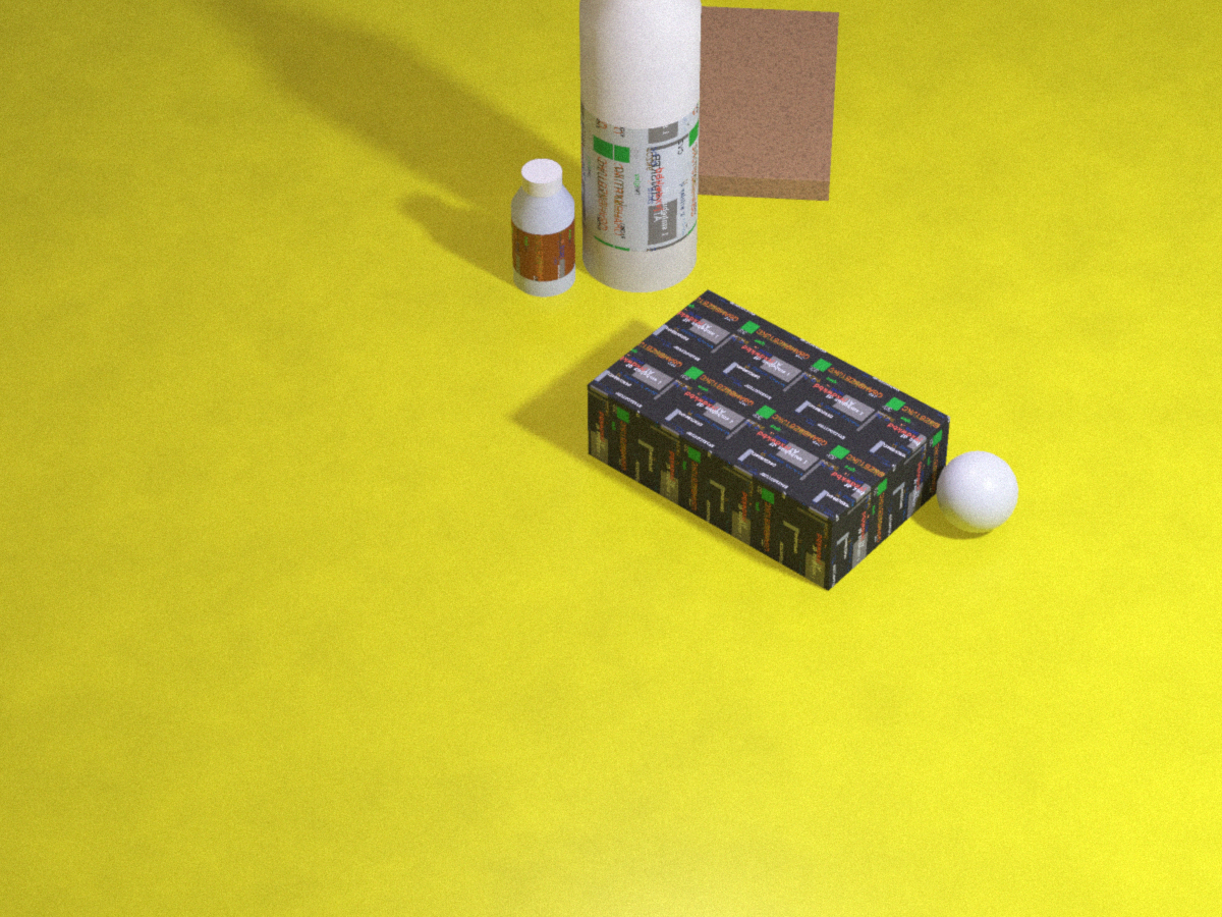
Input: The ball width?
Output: 6 cm
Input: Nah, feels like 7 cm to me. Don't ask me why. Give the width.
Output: 6 cm
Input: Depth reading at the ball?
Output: 220 cm
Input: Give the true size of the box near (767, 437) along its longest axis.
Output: 23 cm
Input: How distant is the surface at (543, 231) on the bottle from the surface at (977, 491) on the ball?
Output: 40 cm
